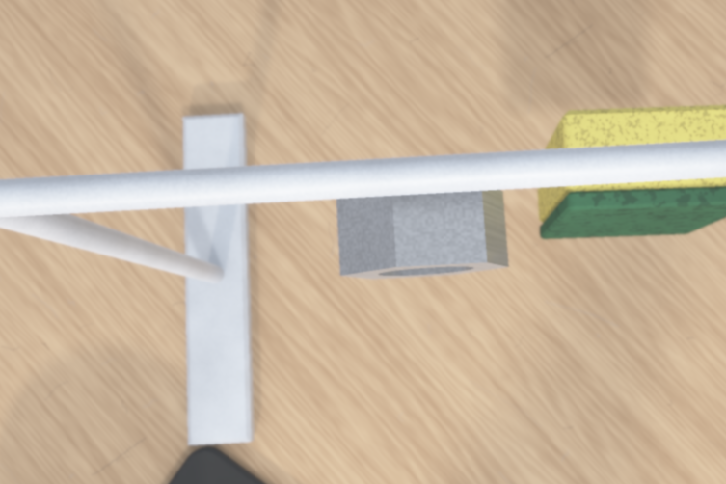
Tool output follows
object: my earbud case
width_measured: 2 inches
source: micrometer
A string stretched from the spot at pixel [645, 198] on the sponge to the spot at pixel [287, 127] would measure 10 inches.
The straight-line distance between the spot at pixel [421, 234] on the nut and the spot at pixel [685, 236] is 11 inches.
